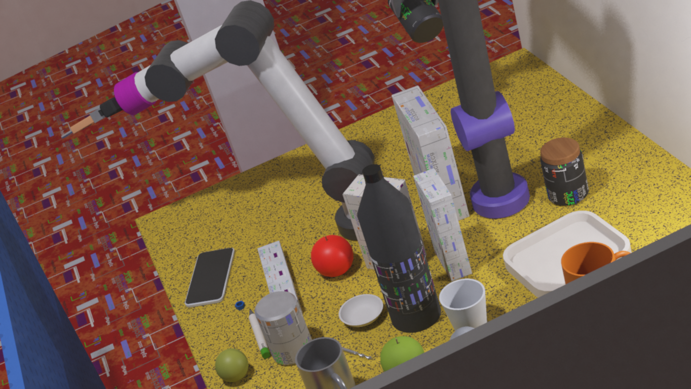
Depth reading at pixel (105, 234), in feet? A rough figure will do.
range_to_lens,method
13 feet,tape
13 feet
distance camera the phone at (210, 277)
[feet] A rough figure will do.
about 8 feet
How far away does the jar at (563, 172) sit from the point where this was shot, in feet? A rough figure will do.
about 7 feet
